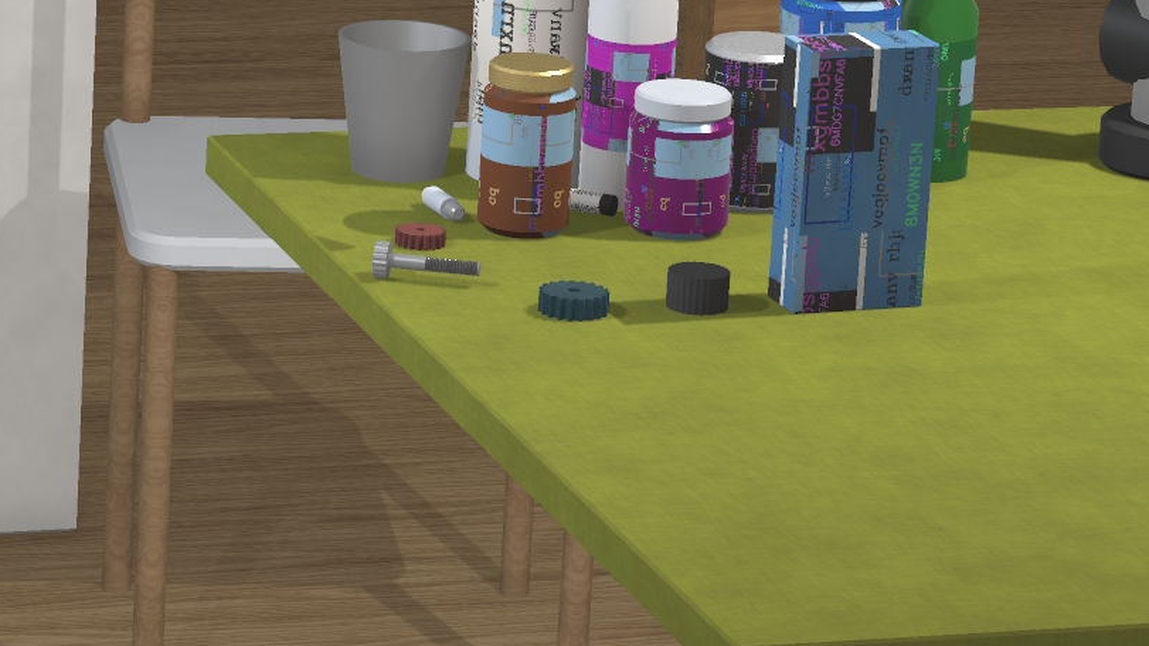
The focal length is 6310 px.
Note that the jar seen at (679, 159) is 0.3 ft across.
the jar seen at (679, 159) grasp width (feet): 0.3
